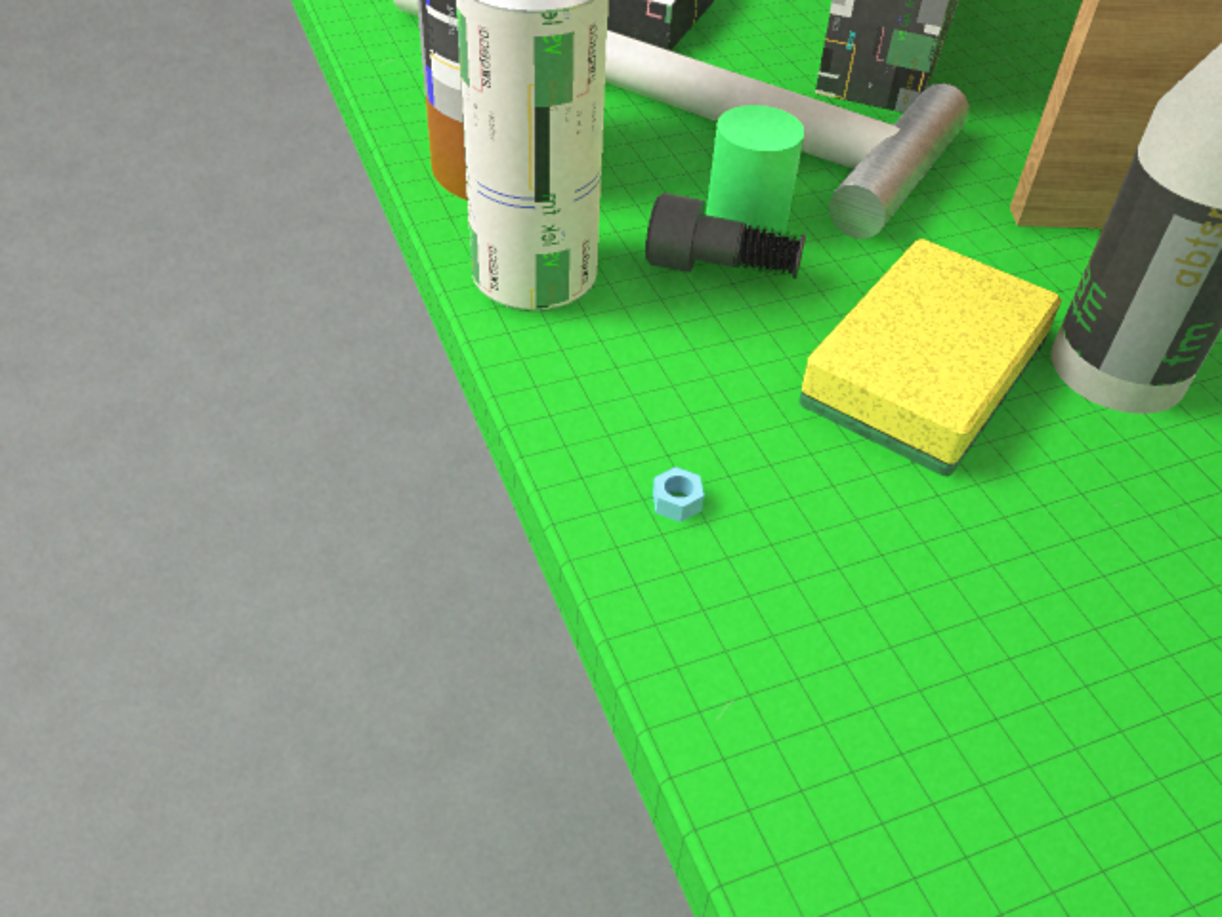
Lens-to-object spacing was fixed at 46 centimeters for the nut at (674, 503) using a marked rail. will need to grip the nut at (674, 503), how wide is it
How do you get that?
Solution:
Distance from the camera = 46.0 cm (given)
Edge pixels: (653, 494), (701, 494)
Size in the image = 701 - 653 = 48 px
Focal length ≈ 1130 px
True size = distance from the camera · size in the image / focal length = 46.0 · 48 / 1130 = 2.0 cm
